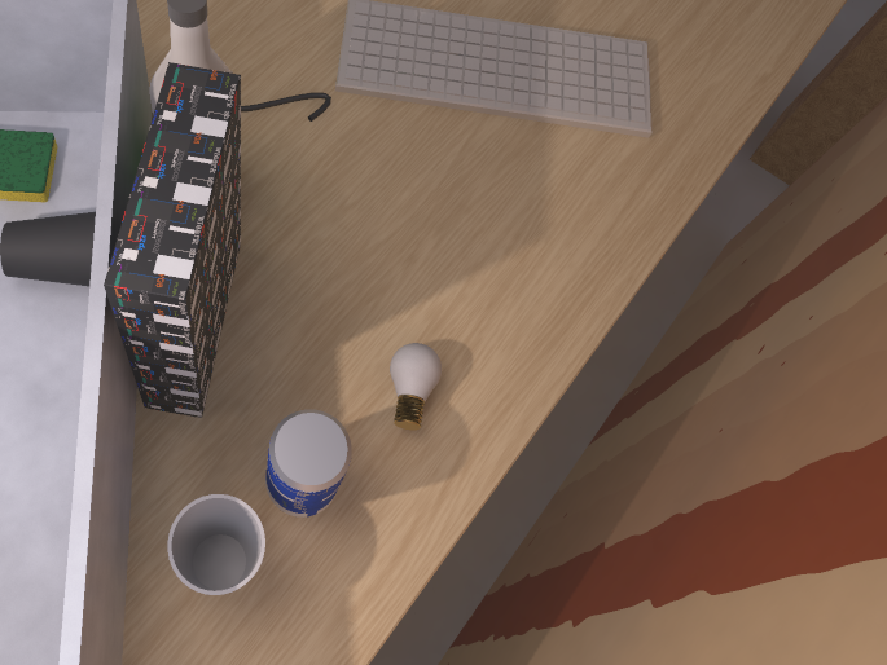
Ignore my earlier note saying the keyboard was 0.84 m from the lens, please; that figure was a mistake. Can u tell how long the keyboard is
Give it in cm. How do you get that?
Depth ~ 102.7 cm
Edge pixels: (342, 44), (648, 90)
Apparent span = sqrt((648 - 342)**2 + (90 - 44)**2) = 309 px
Focal length ~ 900 px
True span = depth * apparent span / focal length = 102.7 * 309 / 900 = 35.3 cm
